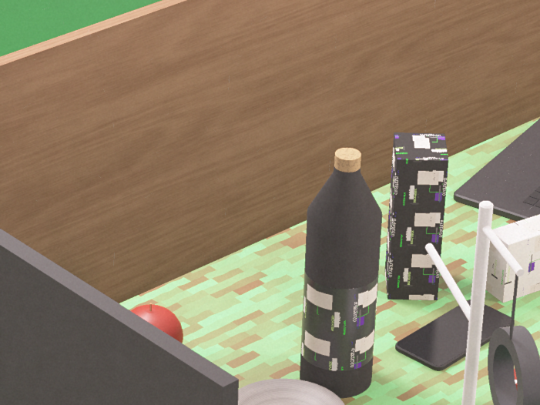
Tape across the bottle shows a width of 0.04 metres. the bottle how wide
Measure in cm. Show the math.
Physical size = 4.0 cm (as stated)
No estimate is needed, so the answer is 4.0 cm.
